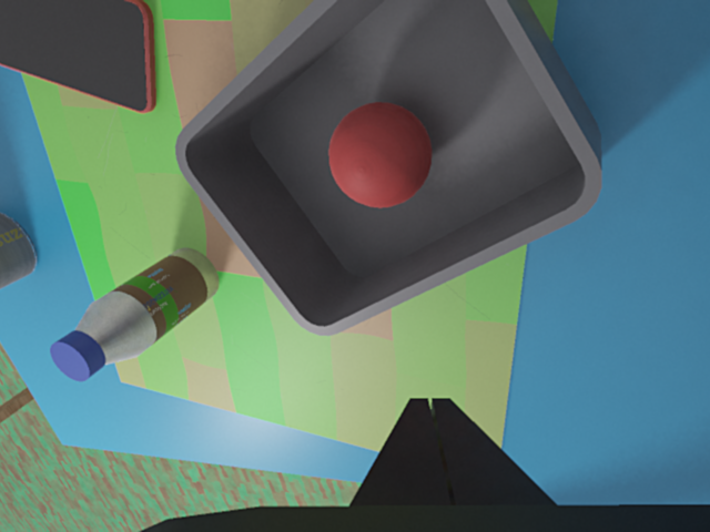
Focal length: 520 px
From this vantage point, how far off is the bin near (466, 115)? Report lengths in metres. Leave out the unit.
0.287
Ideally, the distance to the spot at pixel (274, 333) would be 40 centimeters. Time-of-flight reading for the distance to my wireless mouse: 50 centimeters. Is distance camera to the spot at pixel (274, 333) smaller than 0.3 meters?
no
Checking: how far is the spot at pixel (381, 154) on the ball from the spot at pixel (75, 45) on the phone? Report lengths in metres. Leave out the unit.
0.245
